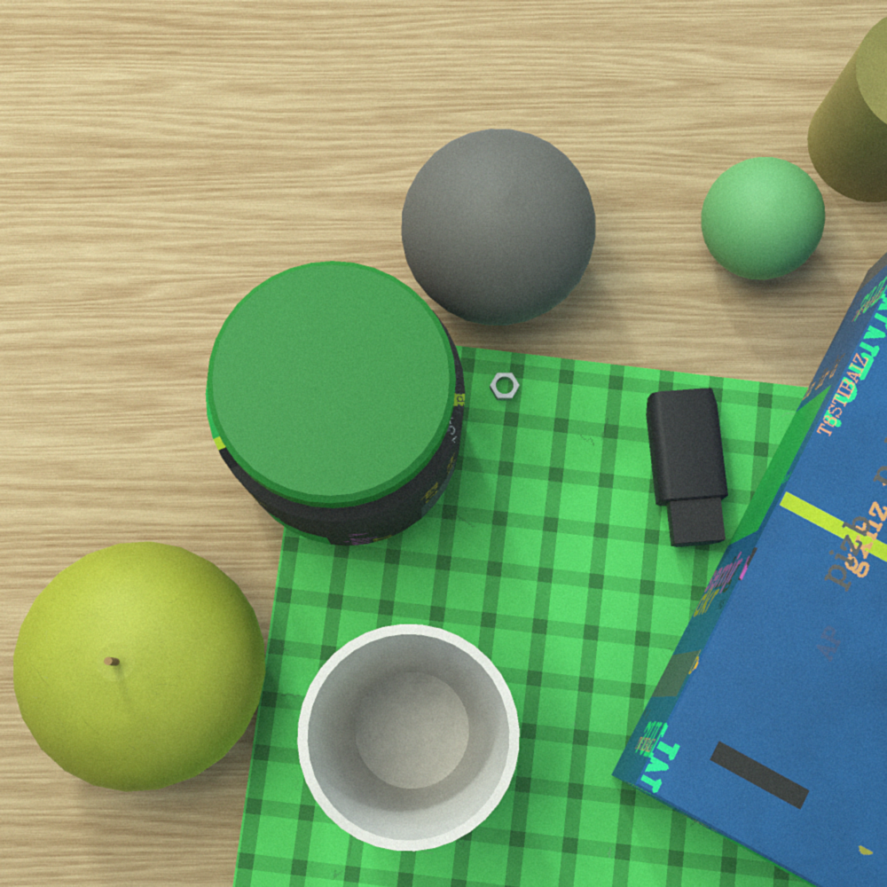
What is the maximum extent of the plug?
Approximately 58 millimetres.
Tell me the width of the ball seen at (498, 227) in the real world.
Approximately 68 millimetres.
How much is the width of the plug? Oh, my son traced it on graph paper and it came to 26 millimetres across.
26 millimetres.
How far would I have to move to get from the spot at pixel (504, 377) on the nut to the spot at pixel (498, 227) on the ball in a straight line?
Approximately 72 millimetres.
